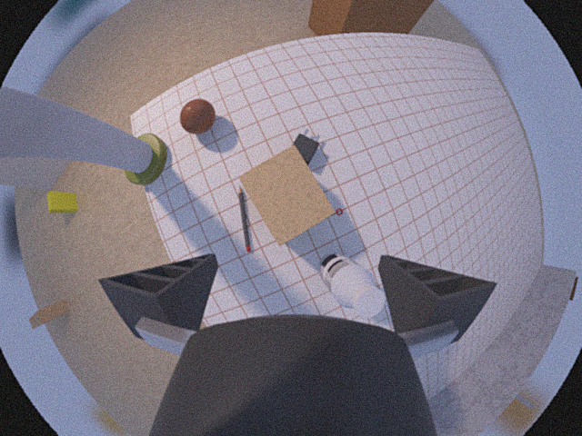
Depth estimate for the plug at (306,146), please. I'd say 266 mm.
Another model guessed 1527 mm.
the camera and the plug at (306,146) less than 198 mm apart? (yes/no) no
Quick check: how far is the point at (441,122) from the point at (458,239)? roughly 252 mm
